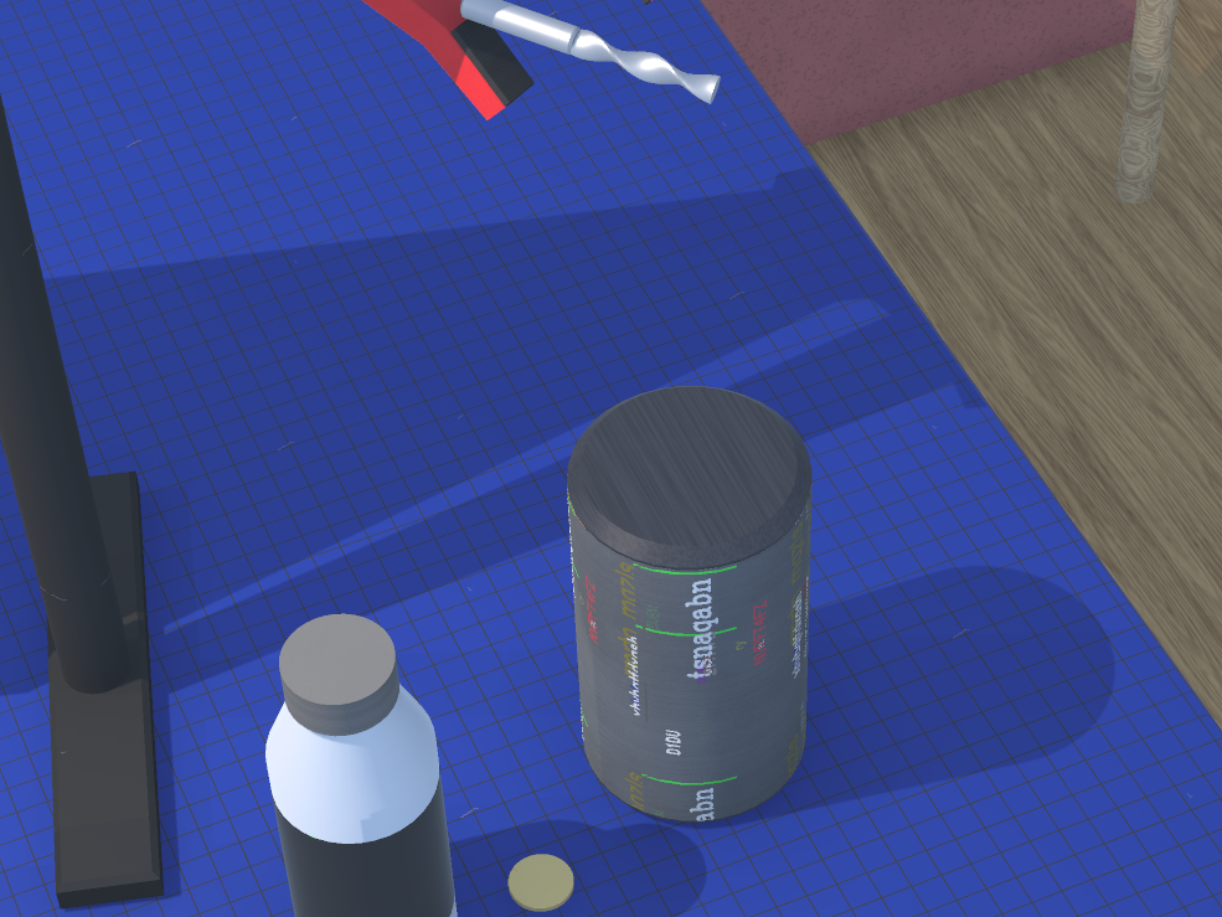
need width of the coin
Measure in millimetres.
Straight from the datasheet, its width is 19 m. 19 m can't be right. It looks like about 19 mm.
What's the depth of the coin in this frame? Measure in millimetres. Depth: 915 mm.
